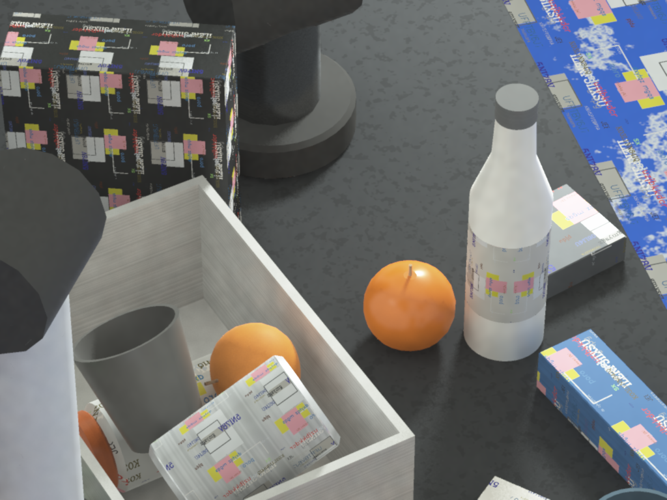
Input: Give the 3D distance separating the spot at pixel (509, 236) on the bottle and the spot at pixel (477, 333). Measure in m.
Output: It comes to 0.11m.
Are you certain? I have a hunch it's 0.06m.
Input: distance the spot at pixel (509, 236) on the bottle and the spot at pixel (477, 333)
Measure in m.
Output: 0.11m or so.
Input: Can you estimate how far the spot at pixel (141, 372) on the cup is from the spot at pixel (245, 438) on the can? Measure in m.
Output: They're about 0.09m apart.
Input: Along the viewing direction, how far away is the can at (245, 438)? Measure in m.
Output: That's 1.83m.
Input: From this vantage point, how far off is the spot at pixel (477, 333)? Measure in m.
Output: I'd estimate 2.07m.
